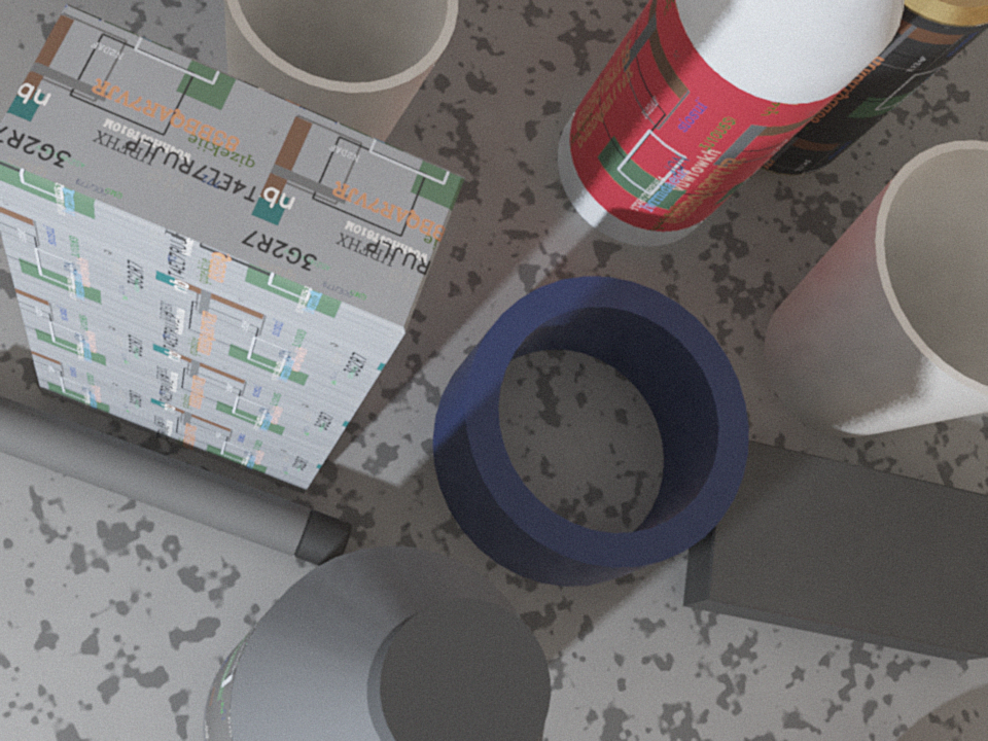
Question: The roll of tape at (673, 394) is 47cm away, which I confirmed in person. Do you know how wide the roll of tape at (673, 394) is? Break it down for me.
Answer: Distance = 47.0 cm (as stated)
Edge pixels: (477, 343), (708, 532)
Size in pixels = sqrt((708 - 477)**2 + (532 - 343)**2) = 298 px
Focal length ~ 1270 px
True size = distance * size in pixels / focal length = 47.0 * 298 / 1270 = 11.0 cm
